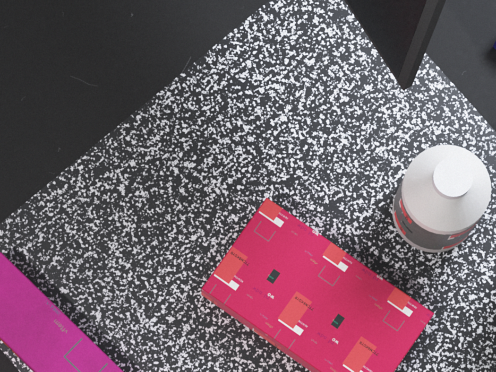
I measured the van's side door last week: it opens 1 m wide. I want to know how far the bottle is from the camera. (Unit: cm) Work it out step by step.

True span ≈ 6.6 cm
Edge pixels: (402, 179), (479, 218)
Apparent span = sqrt((479 - 402)^2 + (218 - 179)^2) = 86 px
Focal length ≈ 2530 px
Distance = focal length * true span / apparent span = 2530 * 6.6 / 86 = 194.2 cm
